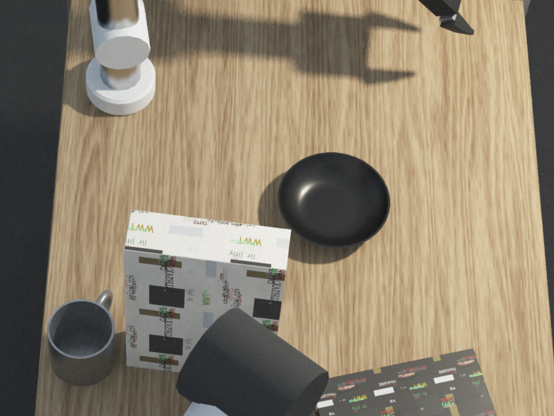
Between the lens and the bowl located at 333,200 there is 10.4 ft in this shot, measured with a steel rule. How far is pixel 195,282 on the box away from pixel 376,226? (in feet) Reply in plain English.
It comes to 1.7 ft.

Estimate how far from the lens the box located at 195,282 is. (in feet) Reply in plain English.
It's 8.9 ft away.

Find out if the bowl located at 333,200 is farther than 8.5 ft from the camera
yes

